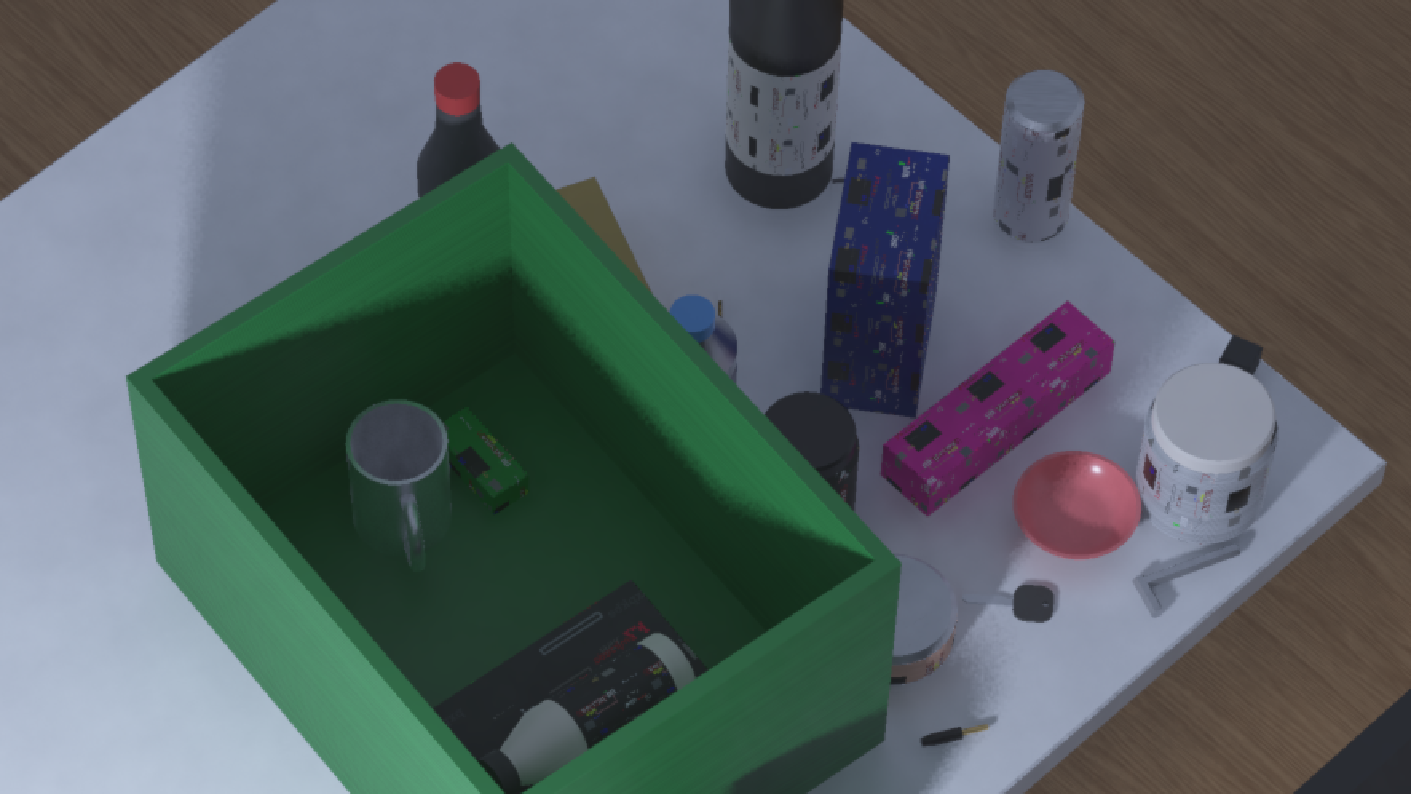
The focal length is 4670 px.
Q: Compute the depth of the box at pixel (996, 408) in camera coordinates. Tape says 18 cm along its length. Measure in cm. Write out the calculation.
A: Real span = 18.0 cm (given)
Edges: (895, 488), (1099, 328)
Span in the image = sqrt((1099 - 895)^2 + (488 - 328)^2) = 259 px
Depth = focal length * real span / span in the image = 4670 * 18.0 / 259 = 324.6 cm
